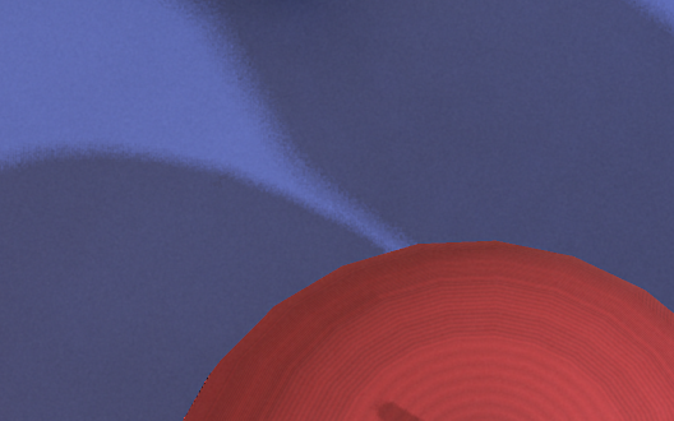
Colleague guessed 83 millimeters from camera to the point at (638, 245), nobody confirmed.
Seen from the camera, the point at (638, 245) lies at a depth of 377 millimeters.
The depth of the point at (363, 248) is 377 millimeters.
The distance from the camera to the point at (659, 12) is 393 millimeters.
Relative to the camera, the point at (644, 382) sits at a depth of 295 millimeters.
